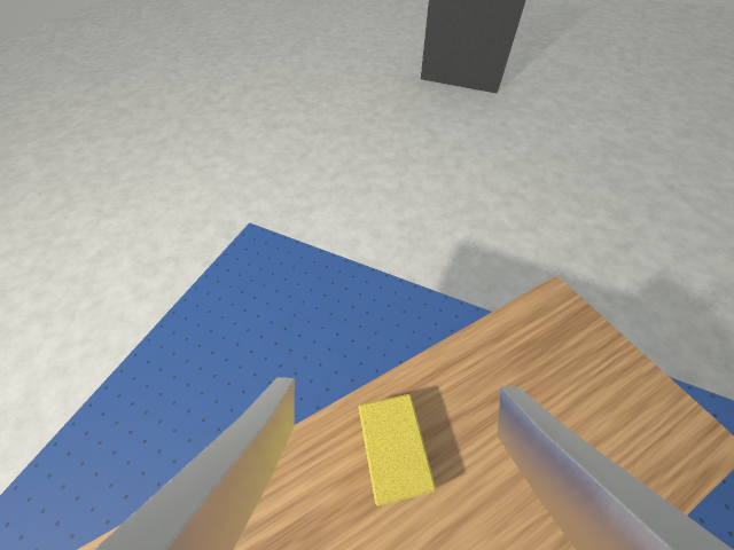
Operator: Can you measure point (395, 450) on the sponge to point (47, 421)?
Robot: 128.2 cm
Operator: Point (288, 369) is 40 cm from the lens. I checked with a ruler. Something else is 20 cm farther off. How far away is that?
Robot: 60 cm
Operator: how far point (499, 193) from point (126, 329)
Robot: 168.7 cm
